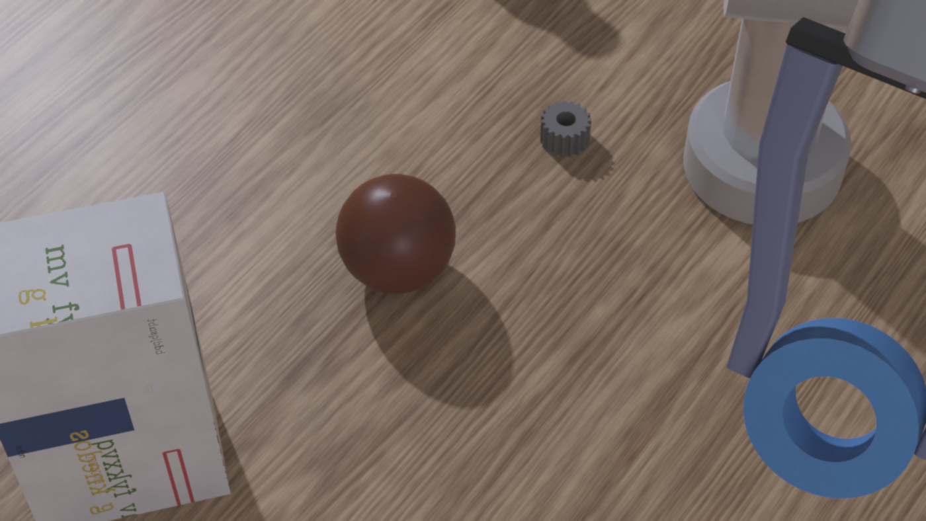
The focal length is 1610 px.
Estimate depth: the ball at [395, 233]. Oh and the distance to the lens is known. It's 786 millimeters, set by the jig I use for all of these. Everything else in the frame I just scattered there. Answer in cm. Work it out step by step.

Depth ≈ 78.6 cm (given)
Answer: 78.6 cm
